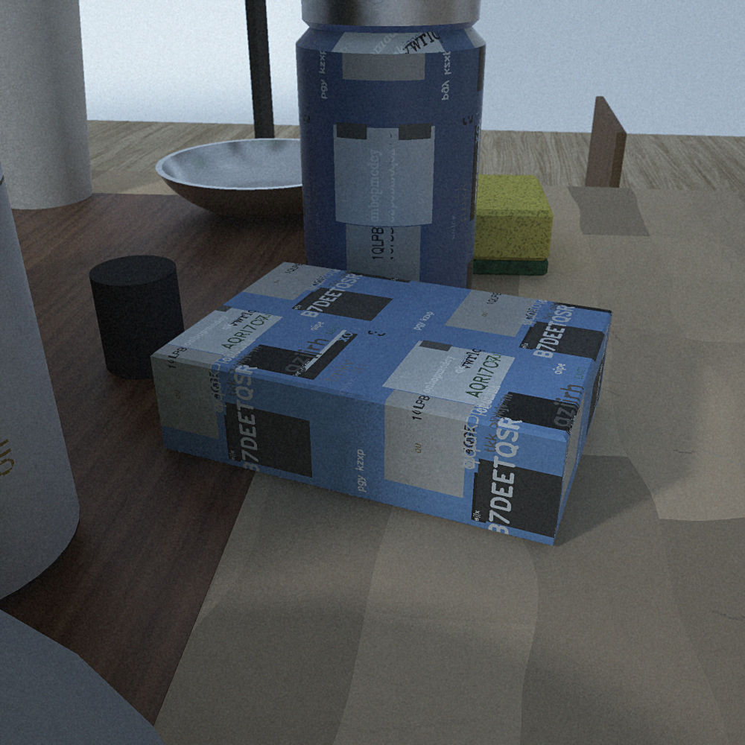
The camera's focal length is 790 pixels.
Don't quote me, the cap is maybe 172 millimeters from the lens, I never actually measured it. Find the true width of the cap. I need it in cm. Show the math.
Depth ≈ 24.1 cm
Opposite edges: (99, 324), (181, 309)
Size in pixels = √((181 − 99)² + (324 − 309)²) = 83 px
Physical size = depth × size in pixels / focal length = 24.1 × 83 / 790 = 2.5 cm
